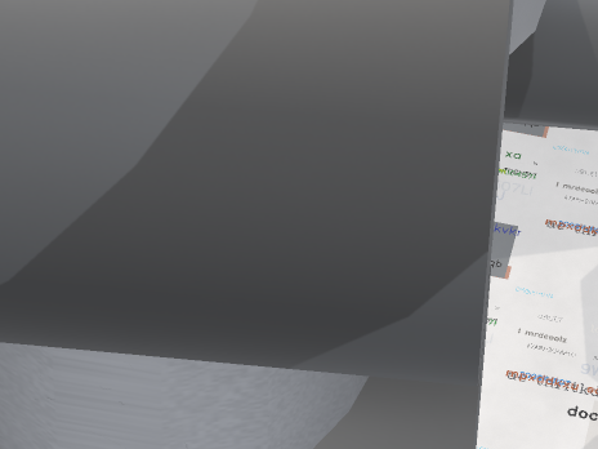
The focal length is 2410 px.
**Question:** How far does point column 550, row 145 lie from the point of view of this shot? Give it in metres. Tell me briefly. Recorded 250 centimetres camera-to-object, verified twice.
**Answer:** The z-distance from the camera to point column 550, row 145 is 2.5 metres.

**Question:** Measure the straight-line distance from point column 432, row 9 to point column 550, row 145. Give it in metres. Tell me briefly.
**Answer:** Taking depth into account, point column 432, row 9 and point column 550, row 145 are 2.067 metres apart.

